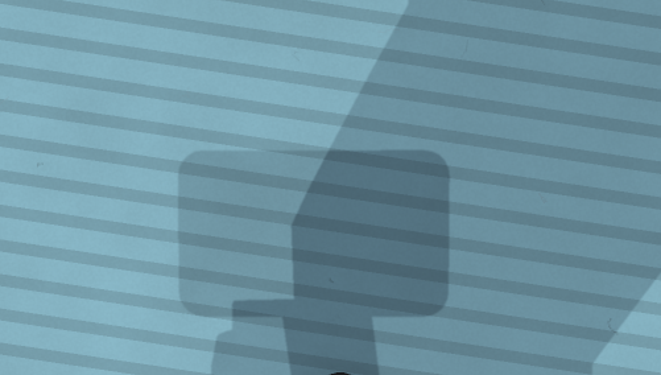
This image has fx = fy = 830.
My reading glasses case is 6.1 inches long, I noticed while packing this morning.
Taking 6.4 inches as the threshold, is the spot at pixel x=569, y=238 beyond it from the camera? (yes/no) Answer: yes
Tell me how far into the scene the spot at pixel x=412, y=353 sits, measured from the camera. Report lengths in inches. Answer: The depth is 8.7 inches.
